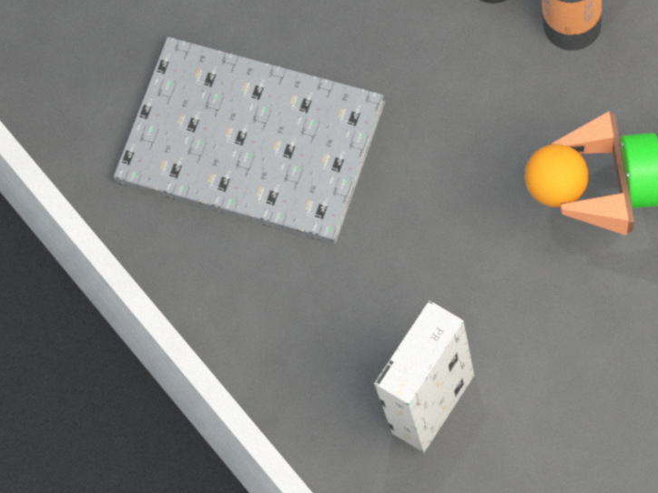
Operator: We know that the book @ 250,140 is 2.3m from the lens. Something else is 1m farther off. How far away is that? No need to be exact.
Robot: 3.3m
